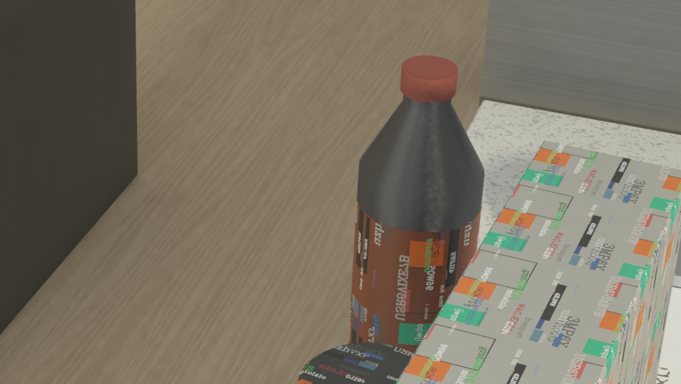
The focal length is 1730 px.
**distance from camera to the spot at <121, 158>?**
approximately 102.5 inches

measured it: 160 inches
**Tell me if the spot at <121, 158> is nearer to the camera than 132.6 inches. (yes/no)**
no

